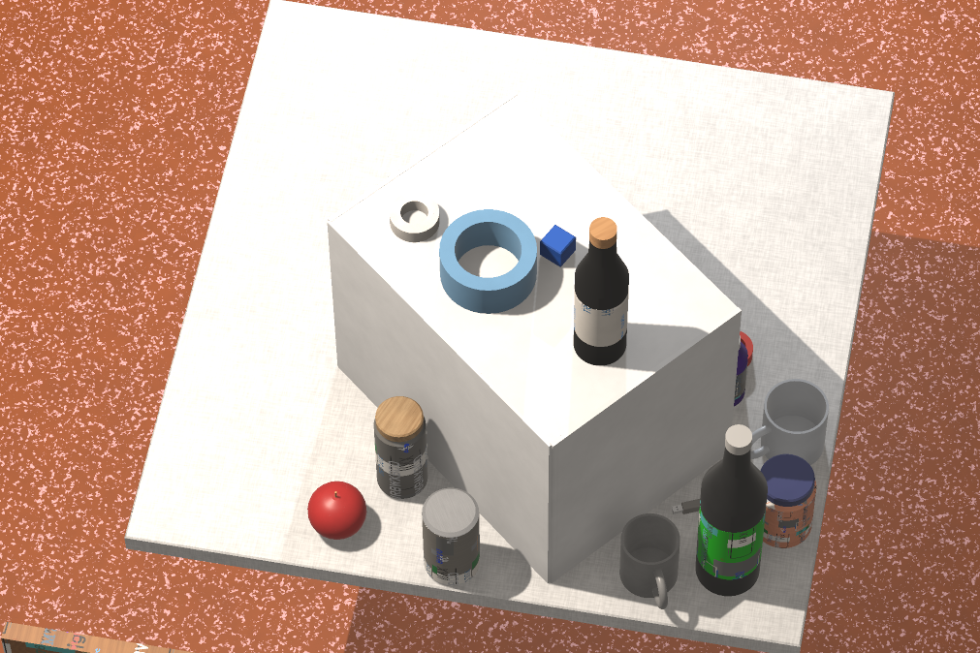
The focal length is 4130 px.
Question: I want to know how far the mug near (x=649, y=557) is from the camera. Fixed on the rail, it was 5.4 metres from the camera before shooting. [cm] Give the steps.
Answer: Depth ≈ 540.0 cm (given)
So the depth is 540.0 cm.
